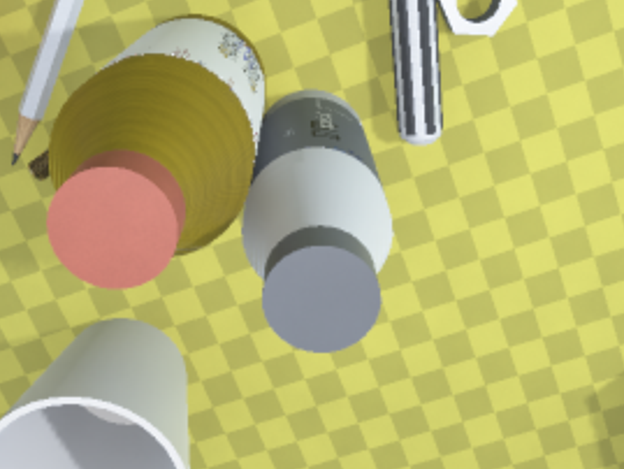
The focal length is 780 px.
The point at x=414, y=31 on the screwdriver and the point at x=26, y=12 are 157 mm apart.
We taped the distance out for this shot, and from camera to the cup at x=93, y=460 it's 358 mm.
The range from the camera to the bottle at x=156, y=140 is 190 mm.
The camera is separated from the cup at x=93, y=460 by 358 mm.
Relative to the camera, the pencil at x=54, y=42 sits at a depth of 302 mm.
